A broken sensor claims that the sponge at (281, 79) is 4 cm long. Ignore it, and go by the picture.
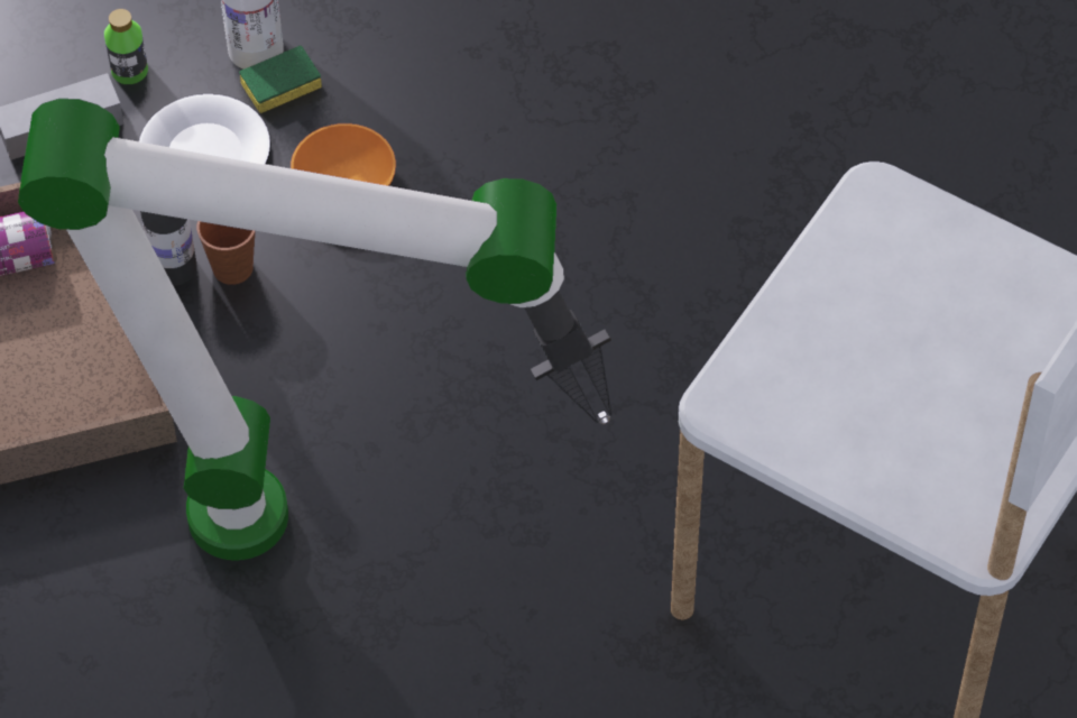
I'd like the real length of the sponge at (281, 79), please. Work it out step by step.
Depth ≈ 430.1 cm
Edge pixels: (247, 93), (313, 64)
Span in the image = sqrt((313 - 247)^2 + (93 - 64)^2) = 72 px
Focal length ≈ 3180 px
True span = depth * span in the image / focal length = 430.1 * 72 / 3180 = 9.7 cm
